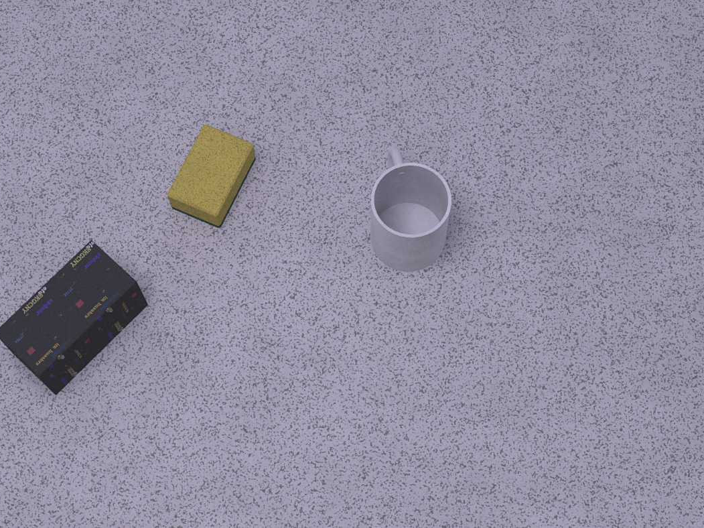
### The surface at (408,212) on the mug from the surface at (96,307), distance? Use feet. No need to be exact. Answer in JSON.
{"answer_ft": 1}

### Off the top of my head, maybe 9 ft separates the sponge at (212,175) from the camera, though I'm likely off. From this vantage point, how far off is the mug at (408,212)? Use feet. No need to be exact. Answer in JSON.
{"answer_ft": 5}

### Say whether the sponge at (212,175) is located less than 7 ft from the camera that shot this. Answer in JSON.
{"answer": true}

